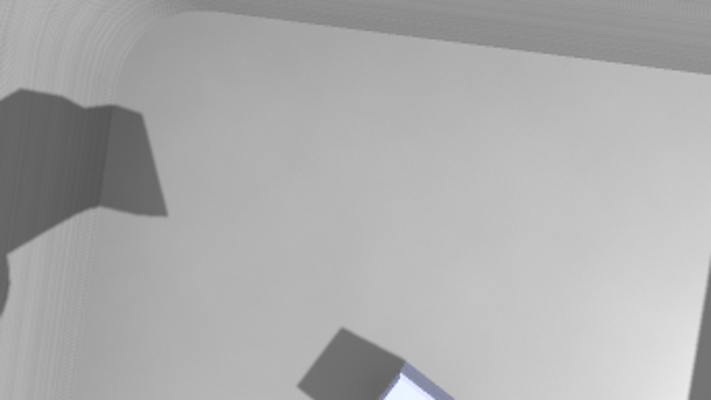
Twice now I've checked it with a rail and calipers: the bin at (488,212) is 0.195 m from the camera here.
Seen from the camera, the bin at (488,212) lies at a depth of 0.195 m.
